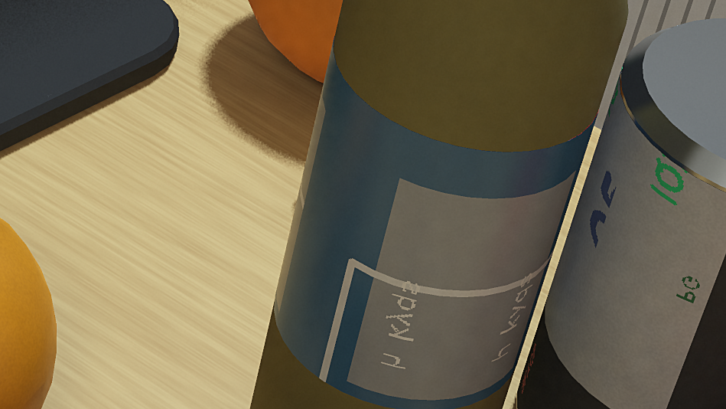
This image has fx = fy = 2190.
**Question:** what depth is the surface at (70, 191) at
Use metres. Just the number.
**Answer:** 0.6

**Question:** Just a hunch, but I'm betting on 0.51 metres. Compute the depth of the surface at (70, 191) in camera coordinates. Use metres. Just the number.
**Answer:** 0.6

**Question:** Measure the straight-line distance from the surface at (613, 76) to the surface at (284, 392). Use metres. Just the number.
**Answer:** 0.5

